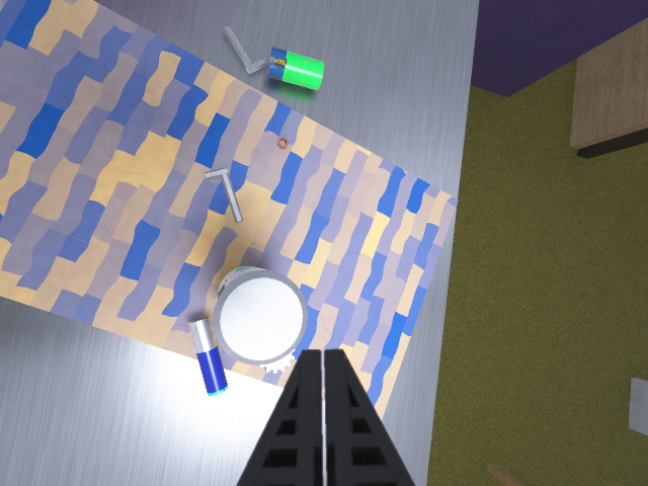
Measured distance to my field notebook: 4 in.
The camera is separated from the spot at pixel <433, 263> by 14.7 in.
